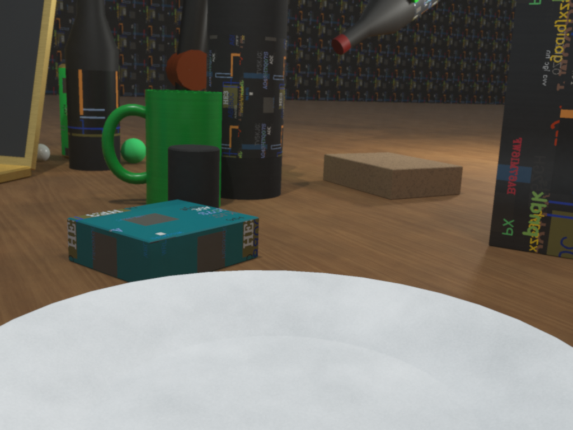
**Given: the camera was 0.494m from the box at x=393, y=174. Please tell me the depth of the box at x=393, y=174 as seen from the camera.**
0.494m

